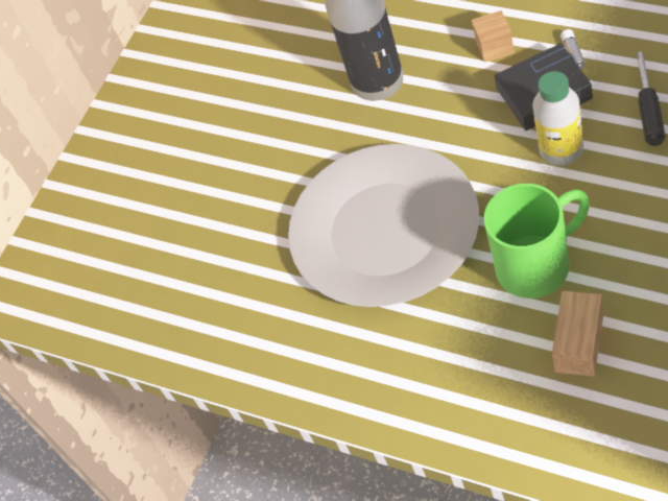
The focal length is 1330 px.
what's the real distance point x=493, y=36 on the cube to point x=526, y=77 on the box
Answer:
0.07 m
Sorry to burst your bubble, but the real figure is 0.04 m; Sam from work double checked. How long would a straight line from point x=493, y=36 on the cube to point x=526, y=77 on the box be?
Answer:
0.04 m
